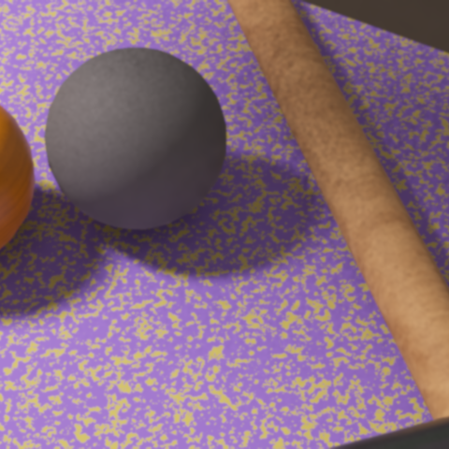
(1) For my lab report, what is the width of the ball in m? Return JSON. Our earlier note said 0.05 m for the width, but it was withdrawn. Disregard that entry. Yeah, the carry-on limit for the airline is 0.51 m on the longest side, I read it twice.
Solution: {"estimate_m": 0.06}
